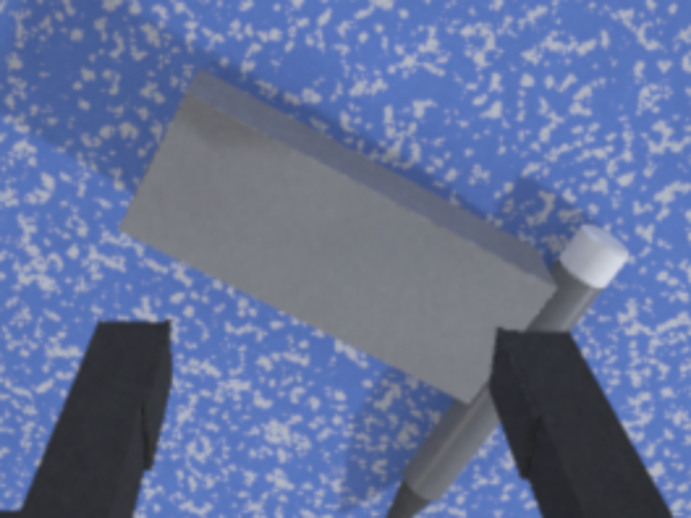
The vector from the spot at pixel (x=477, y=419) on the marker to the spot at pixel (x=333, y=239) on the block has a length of 0.07 metres.
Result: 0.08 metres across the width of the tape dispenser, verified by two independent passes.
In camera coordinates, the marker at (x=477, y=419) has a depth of 0.25 metres.
